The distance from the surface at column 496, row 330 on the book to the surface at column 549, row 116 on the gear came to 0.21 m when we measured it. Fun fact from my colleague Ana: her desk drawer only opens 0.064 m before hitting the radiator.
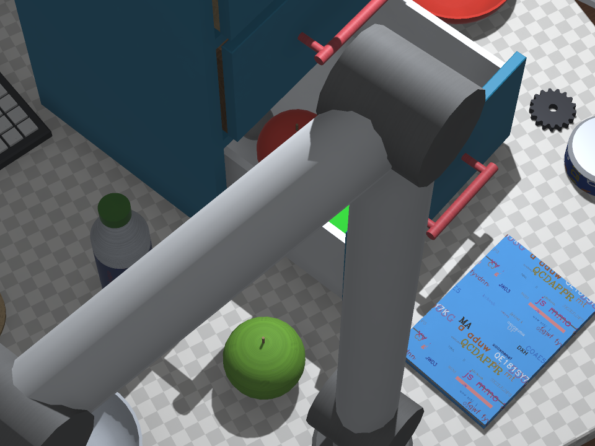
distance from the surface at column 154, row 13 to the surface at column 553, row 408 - 0.44 m
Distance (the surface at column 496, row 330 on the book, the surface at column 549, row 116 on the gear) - 0.21 m
